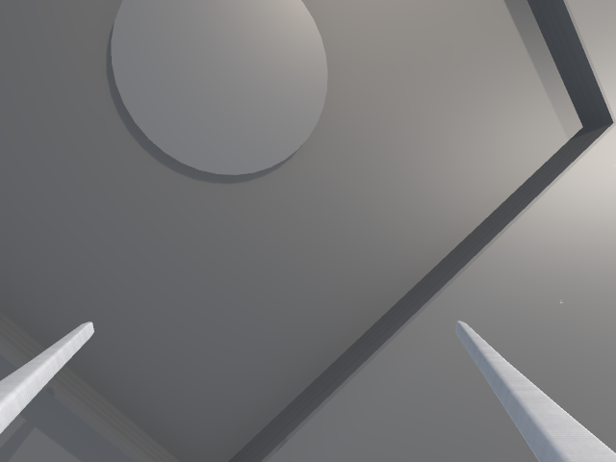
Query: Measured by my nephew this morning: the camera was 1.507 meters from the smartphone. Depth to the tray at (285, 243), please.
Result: 0.177 meters
